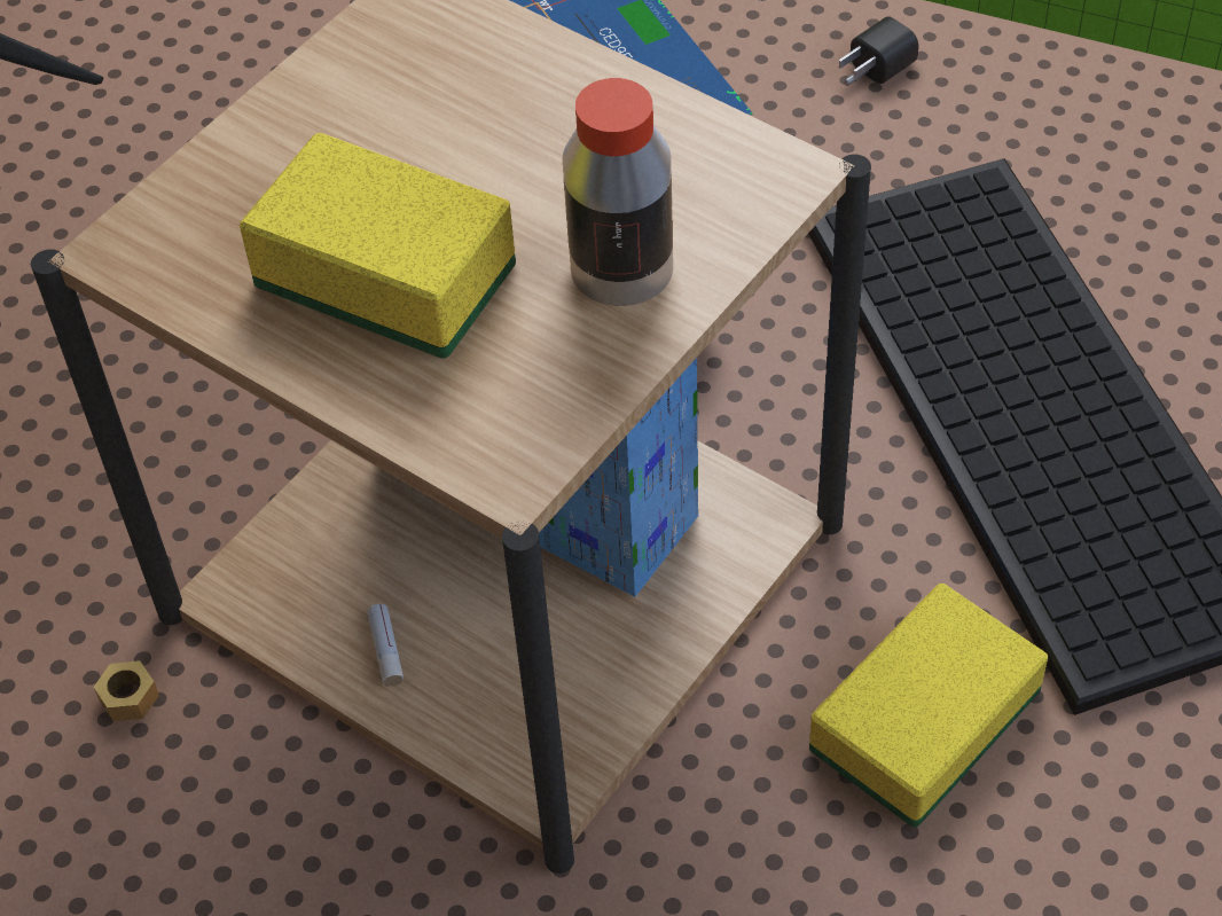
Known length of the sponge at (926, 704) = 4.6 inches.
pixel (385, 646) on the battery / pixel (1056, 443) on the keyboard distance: 15.7 inches.
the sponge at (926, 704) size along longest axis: 4.6 inches.
